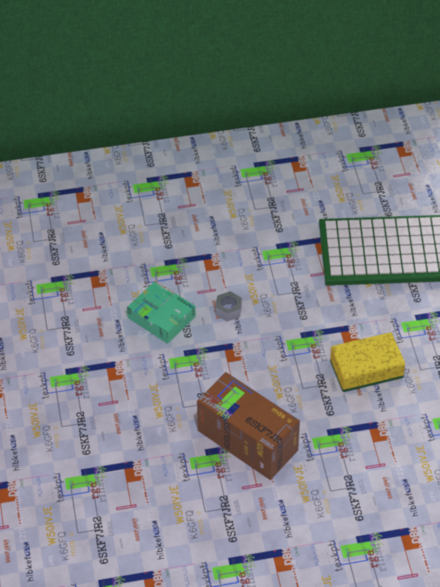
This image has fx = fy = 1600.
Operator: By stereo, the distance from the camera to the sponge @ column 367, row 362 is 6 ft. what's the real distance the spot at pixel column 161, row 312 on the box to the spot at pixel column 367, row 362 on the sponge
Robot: 0.8 ft
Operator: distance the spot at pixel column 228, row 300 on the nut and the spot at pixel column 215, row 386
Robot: 0.6 ft
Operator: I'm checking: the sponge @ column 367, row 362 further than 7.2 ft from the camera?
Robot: No
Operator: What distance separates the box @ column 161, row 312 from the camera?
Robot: 6.2 ft
